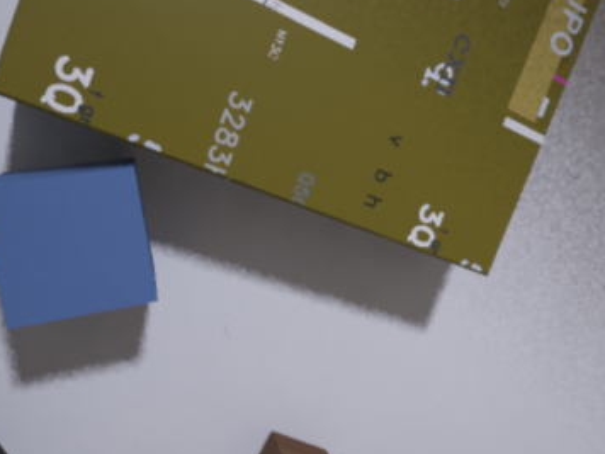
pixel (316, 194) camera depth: 144 millimetres
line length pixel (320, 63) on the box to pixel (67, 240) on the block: 68 millimetres
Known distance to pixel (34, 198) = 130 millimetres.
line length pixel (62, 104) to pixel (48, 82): 5 millimetres
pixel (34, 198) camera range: 130 millimetres
